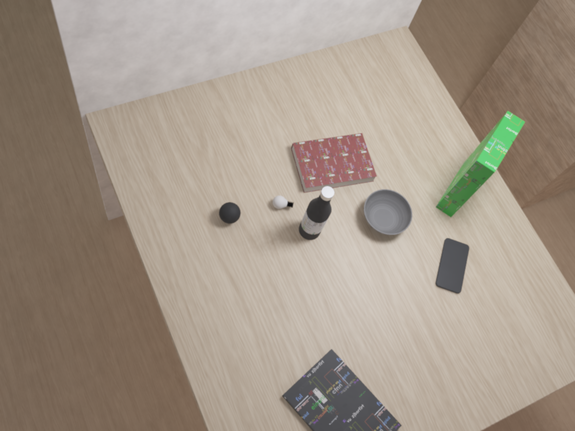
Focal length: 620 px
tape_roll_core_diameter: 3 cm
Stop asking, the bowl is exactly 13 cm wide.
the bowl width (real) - 13 cm
